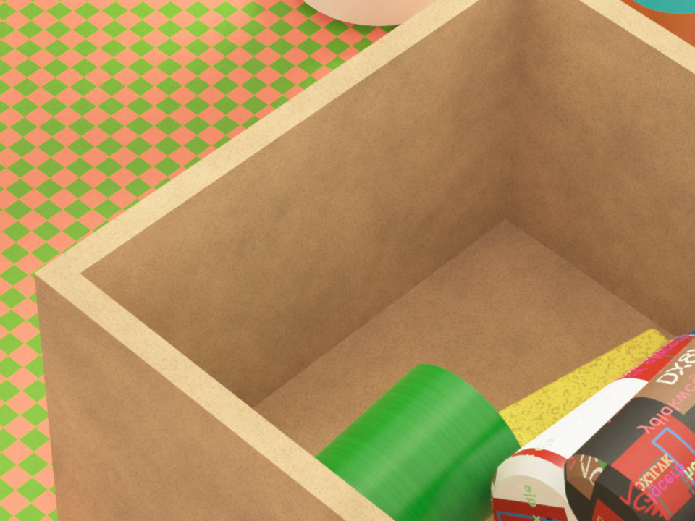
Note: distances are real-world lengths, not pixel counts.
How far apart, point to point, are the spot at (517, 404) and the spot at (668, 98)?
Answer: 154 millimetres
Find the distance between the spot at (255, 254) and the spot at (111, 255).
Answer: 102 millimetres
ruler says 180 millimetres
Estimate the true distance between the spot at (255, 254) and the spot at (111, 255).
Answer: 180 millimetres
